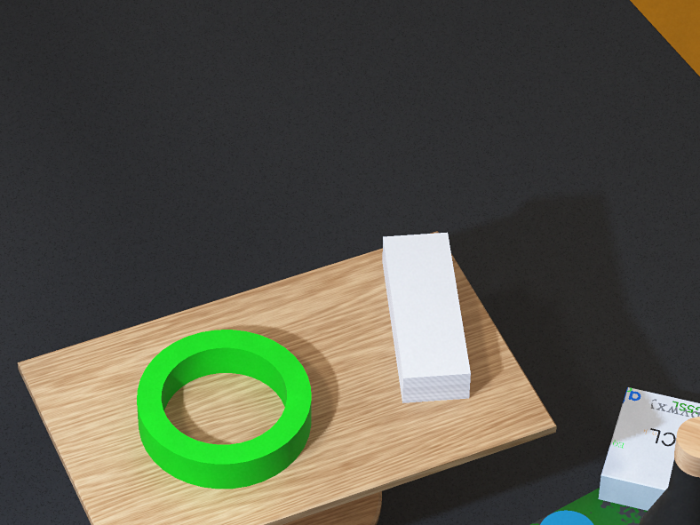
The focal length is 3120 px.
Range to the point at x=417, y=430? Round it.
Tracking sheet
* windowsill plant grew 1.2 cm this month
approx. 190 cm
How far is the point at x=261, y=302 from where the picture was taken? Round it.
approx. 197 cm
